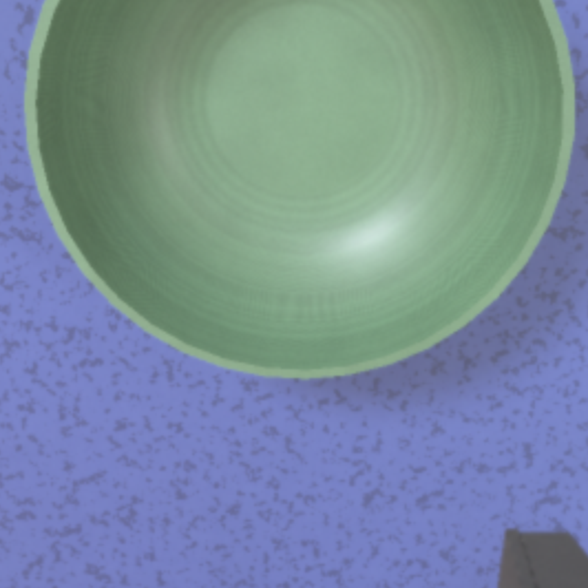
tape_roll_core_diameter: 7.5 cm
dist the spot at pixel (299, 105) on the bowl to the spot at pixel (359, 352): 7.7 cm
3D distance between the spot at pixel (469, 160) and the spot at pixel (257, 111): 6.6 cm
